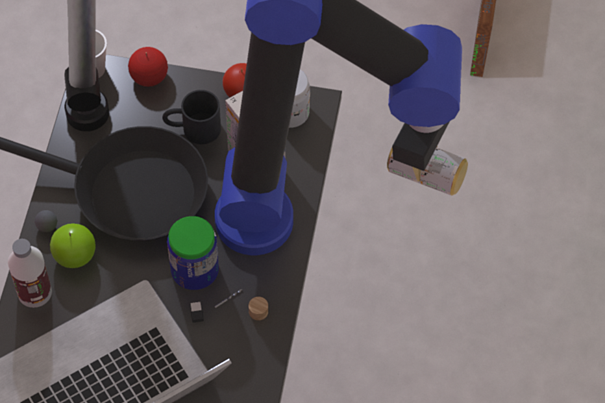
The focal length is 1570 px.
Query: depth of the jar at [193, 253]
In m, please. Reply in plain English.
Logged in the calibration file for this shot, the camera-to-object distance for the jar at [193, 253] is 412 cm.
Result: The distance from the camera to the jar at [193, 253] is 4.12 meters.
